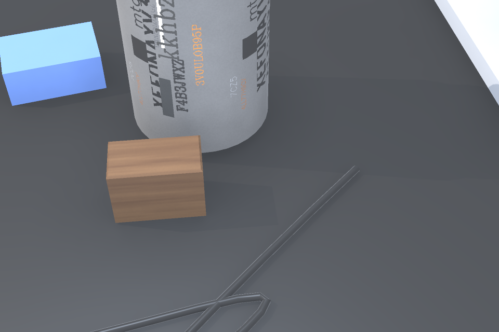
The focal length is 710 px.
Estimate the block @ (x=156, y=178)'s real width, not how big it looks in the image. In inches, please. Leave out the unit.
1.6
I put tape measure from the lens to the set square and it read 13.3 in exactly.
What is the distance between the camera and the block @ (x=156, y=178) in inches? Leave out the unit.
12
